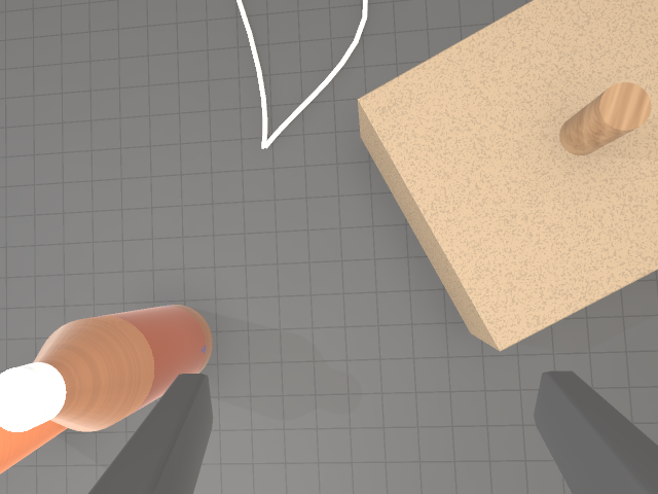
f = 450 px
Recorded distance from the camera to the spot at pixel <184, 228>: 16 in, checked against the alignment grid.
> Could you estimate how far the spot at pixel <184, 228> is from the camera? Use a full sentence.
The range from the camera to the spot at pixel <184, 228> is 16 in.
